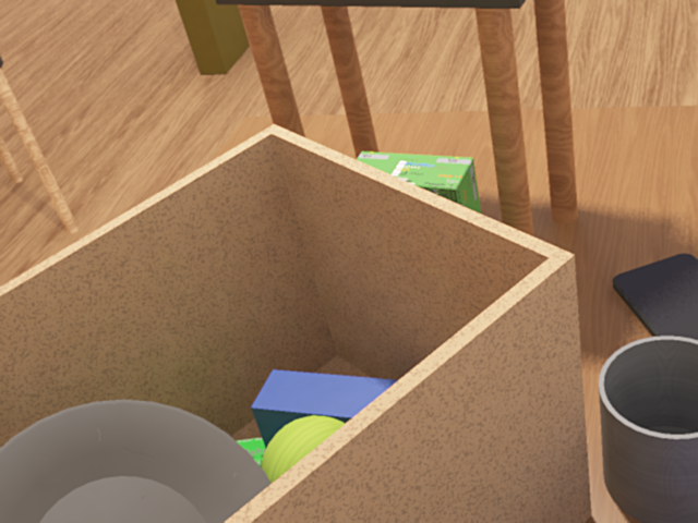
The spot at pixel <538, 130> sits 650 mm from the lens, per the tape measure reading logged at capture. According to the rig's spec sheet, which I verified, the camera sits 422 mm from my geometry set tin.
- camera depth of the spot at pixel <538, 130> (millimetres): 650
